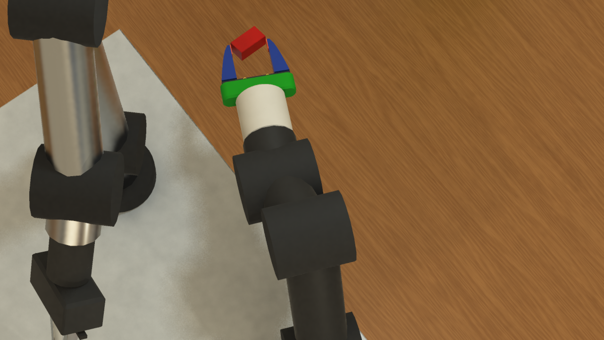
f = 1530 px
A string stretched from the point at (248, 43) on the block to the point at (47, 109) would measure 0.5 m.
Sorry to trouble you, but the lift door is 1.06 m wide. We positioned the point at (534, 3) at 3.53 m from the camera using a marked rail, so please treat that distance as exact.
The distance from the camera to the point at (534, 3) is 3.53 m.
